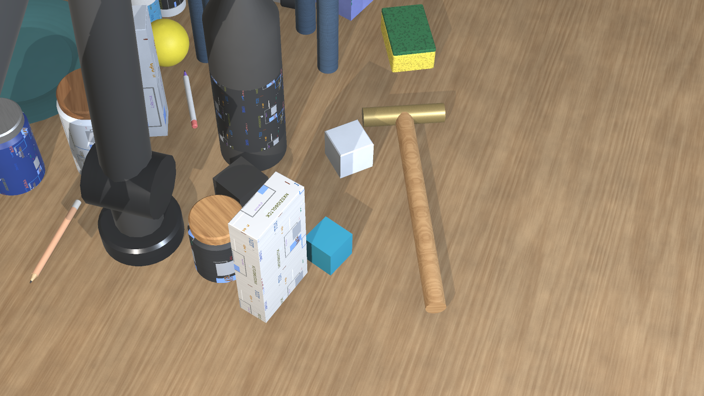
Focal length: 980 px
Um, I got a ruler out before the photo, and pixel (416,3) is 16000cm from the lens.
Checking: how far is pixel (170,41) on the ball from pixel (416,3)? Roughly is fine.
Approximately 38cm
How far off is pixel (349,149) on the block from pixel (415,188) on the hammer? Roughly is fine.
Approximately 10cm
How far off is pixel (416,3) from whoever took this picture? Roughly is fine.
16000cm can't be right. It looks like about 148cm.
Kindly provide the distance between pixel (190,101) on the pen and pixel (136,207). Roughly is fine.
Approximately 28cm
